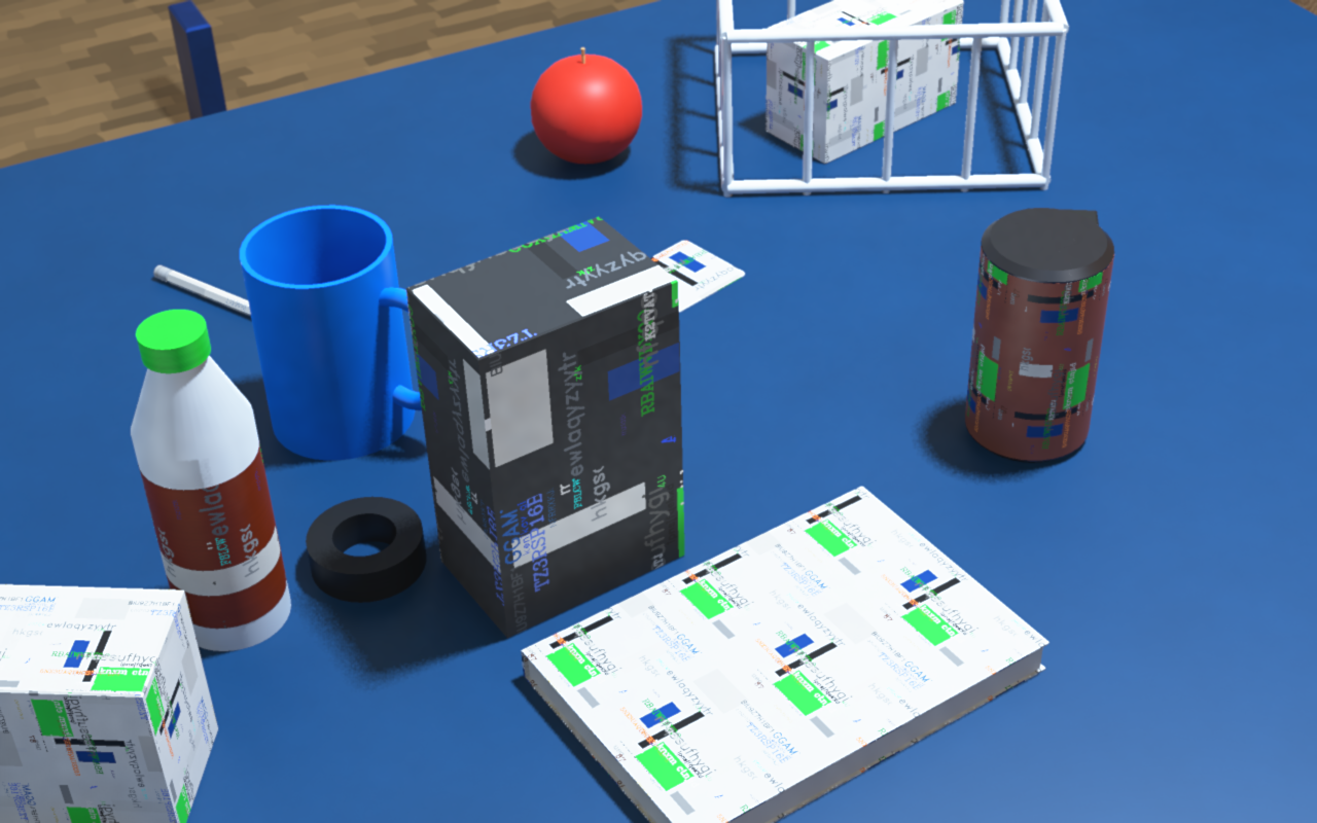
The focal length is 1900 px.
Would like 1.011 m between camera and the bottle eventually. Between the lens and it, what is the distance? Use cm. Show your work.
Real size ≈ 5.3 cm
Edges: (146, 494), (263, 465)
Size in pixels = sqrt((263 - 146)^2 + (494 - 465)^2) = 121 px
Distance = focal length * real size / size in pixels = 1900 * 5.3 / 121 = 83.2 cm
